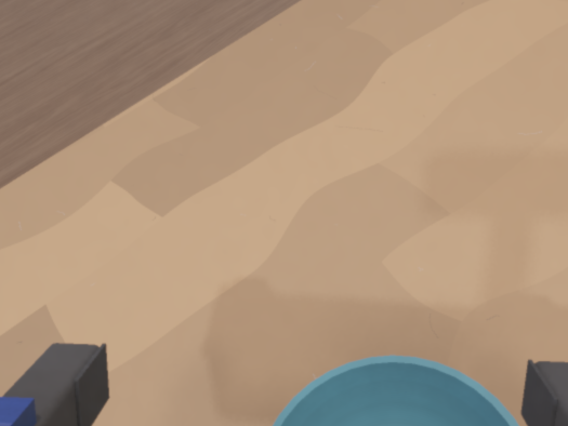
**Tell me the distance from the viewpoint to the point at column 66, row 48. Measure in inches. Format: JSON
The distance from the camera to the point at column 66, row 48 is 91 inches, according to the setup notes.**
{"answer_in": 91}

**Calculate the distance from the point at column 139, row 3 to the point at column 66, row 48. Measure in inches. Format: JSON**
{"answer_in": 12.7}

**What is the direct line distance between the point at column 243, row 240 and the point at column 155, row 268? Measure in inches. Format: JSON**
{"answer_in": 2.2}

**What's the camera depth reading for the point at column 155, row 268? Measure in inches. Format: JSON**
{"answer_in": 15}

